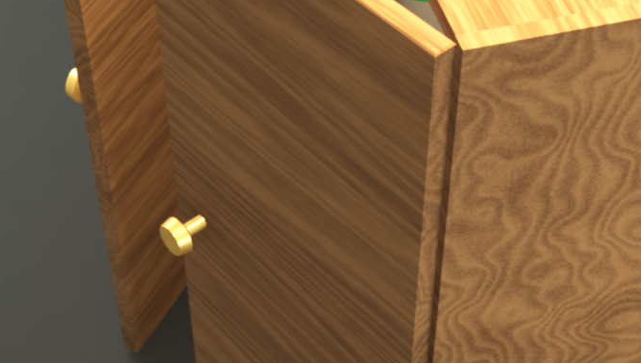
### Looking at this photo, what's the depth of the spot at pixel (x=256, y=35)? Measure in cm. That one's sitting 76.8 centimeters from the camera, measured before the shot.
76.8 centimeters

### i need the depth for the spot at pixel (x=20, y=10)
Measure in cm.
about 158.5 centimeters

